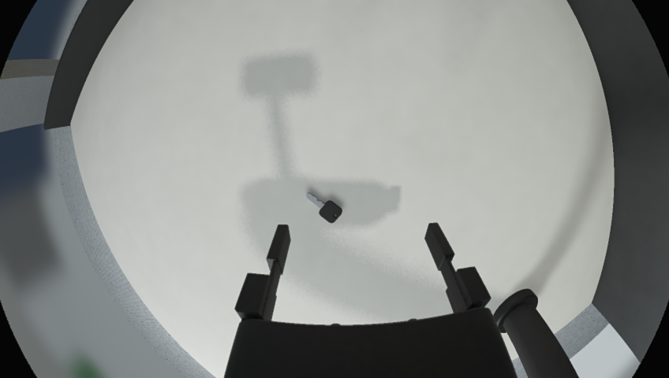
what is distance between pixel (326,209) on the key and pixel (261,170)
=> Around 8.5 cm.
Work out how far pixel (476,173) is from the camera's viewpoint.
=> Around 20.6 cm.
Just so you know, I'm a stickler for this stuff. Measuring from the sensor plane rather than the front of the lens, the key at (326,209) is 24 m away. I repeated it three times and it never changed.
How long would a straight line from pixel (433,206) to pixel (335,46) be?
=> Around 19.9 cm.
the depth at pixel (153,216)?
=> Around 28.5 cm.
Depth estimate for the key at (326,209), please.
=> Roughly 23.5 cm. The 24 m figure must have the wrong number or unit.
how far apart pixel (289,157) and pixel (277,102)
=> Around 6 cm.
